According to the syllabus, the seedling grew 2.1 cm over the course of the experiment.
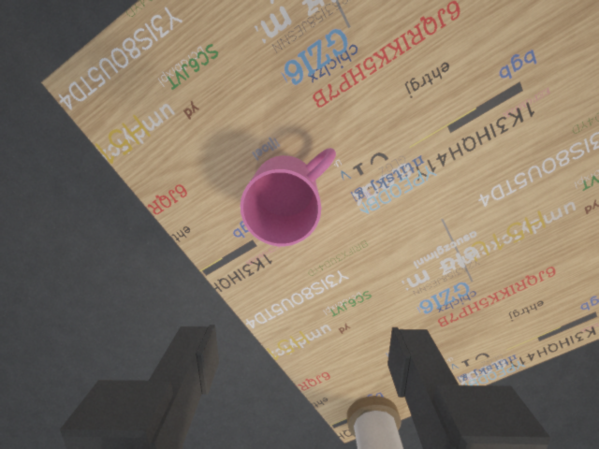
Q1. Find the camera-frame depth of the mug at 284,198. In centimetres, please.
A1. 38.7 centimetres

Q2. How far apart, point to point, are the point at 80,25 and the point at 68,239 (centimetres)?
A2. 70.8 centimetres

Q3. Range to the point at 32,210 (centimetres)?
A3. 107.1 centimetres

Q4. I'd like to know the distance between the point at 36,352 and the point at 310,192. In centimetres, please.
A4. 157.4 centimetres

